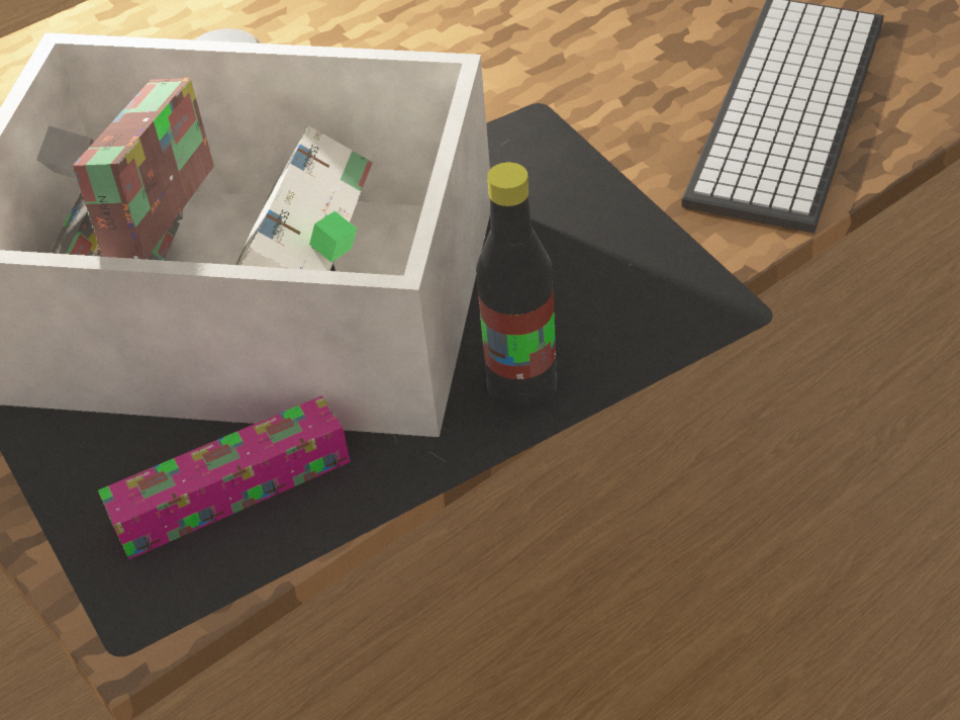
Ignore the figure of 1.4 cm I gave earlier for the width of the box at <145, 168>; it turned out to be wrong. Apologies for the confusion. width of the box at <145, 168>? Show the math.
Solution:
Distance from the camera ≈ 118.4 cm
Edges: (105, 129), (186, 203)
Size in pixels = √((186 - 105)² + (203 - 129)²) = 110 px
Focal length ≈ 1470 px
Physical size = distance from the camera · size in pixels / focal length = 118.4 · 110 / 1470 = 8.9 cm
